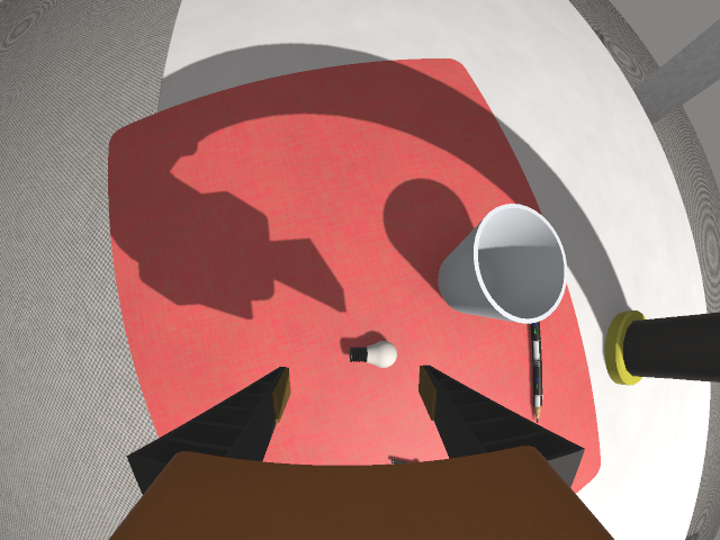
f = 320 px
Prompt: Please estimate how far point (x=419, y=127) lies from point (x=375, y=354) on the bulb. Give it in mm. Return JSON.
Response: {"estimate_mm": 217}

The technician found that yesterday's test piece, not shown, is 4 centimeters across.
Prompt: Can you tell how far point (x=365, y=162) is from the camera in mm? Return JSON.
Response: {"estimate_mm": 273}

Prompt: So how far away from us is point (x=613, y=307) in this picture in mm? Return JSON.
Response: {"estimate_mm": 294}

